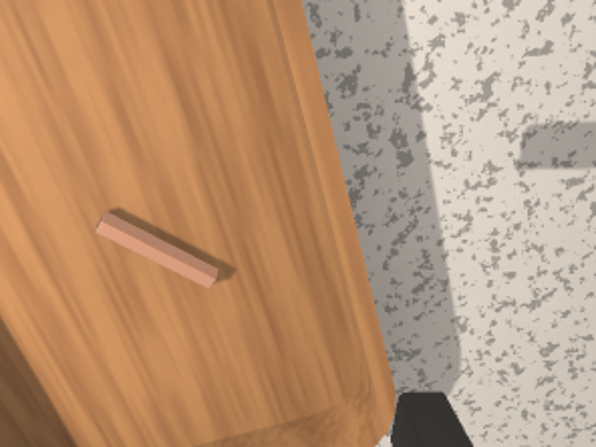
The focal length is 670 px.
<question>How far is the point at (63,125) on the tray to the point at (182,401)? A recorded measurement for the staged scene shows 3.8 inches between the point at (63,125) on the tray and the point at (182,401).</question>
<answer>3.8 inches</answer>
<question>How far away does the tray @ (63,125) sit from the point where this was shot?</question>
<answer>6.5 inches</answer>
